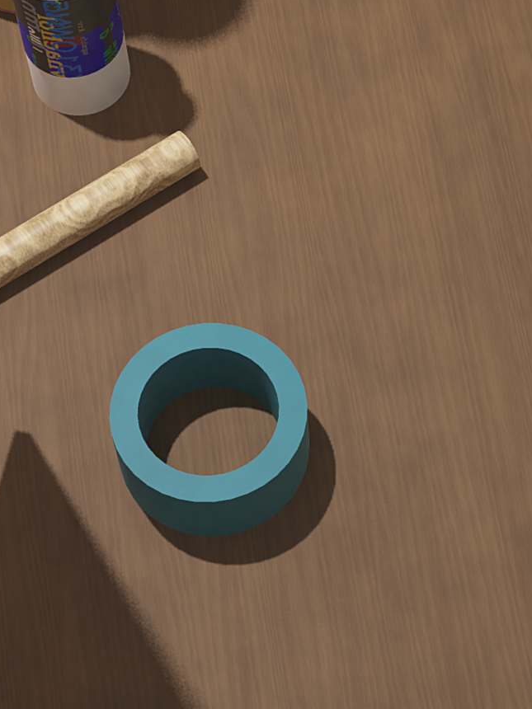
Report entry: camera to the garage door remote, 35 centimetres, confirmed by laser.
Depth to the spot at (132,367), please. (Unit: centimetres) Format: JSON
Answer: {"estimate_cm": 112.3}
